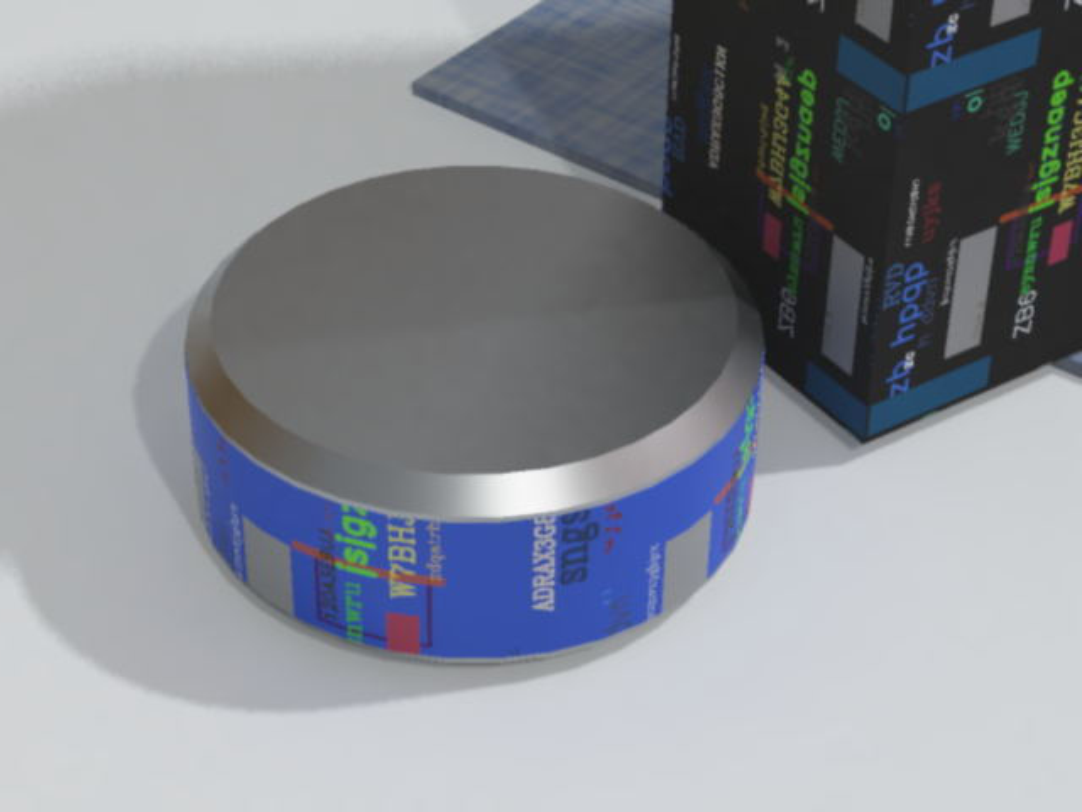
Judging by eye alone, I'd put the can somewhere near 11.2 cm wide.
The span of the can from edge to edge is 8.1 cm.
